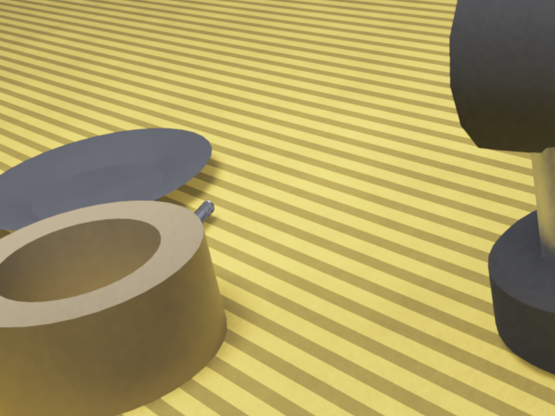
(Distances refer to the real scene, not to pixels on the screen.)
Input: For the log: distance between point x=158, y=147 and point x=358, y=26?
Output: 282 millimeters.
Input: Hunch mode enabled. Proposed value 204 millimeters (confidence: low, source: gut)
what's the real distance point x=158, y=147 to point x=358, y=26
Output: 282 millimeters.
